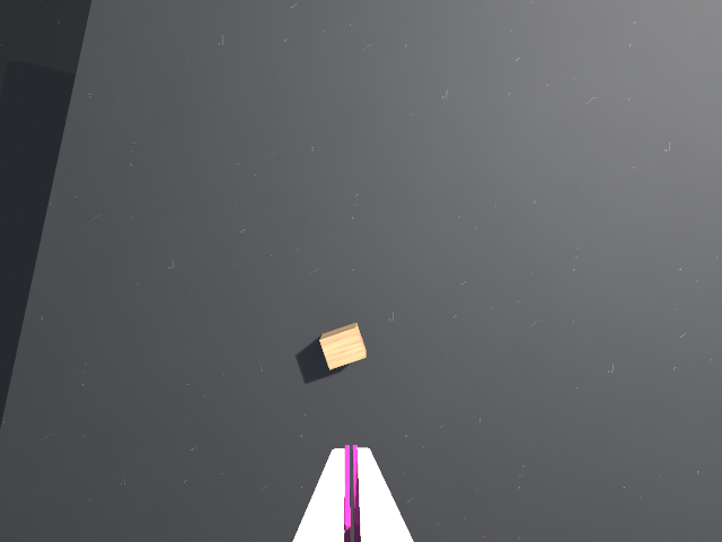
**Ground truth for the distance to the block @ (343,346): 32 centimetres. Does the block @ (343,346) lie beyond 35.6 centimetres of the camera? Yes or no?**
No

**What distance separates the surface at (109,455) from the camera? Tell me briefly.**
35 centimetres.

